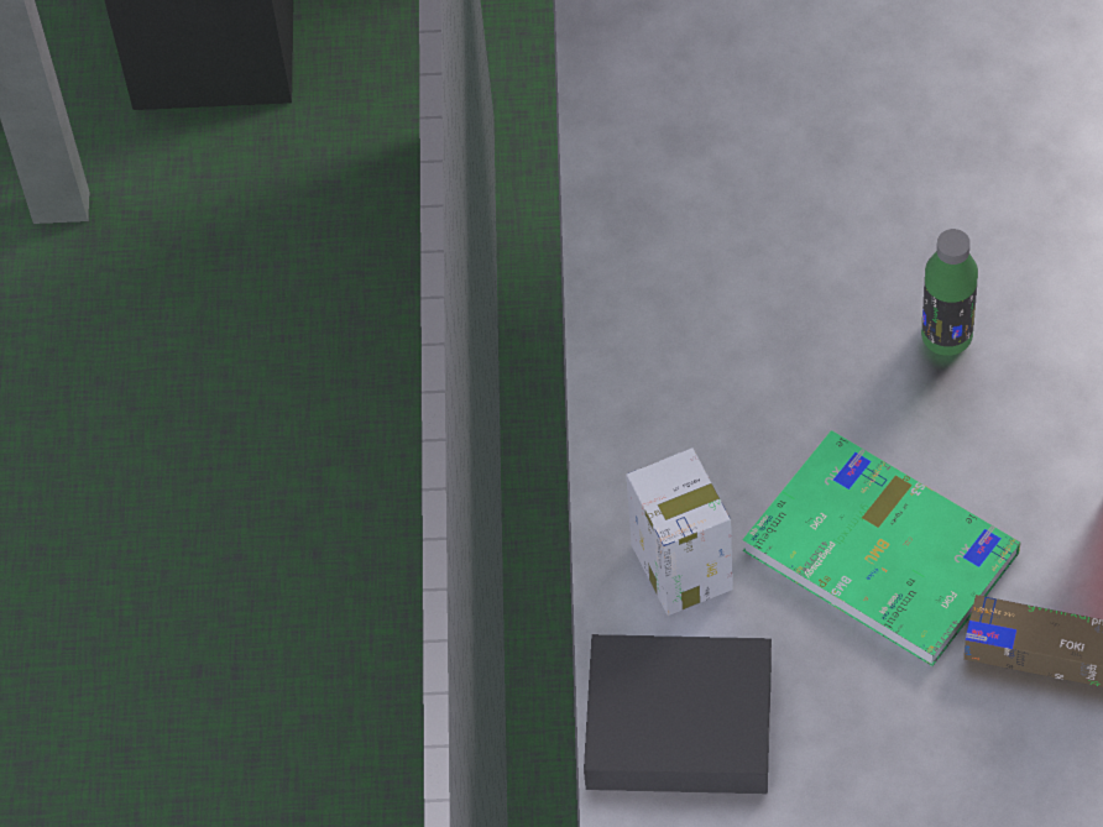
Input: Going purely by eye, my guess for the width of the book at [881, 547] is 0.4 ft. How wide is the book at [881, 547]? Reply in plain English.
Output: The book at [881, 547]: about 0.7 ft.
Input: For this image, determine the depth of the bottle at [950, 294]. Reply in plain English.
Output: I'd estimate 10.8 ft.
